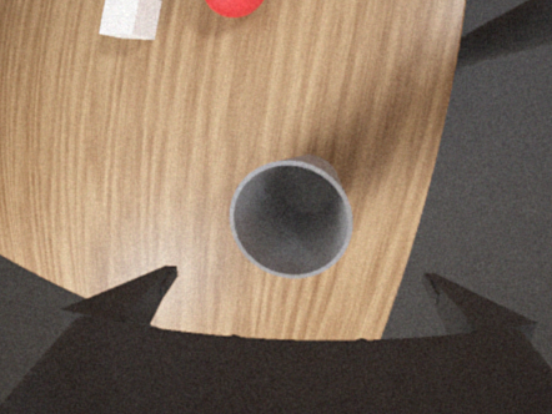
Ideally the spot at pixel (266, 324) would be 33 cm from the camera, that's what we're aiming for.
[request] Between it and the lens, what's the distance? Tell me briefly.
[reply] Somewhere near 39.1 cm.
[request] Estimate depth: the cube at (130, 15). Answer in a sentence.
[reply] The cube at (130, 15) sits about 27.7 cm away.
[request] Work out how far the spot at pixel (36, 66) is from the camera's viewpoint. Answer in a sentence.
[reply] I'd say 36.1 cm.
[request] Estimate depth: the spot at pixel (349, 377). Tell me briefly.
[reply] 7.4 cm.
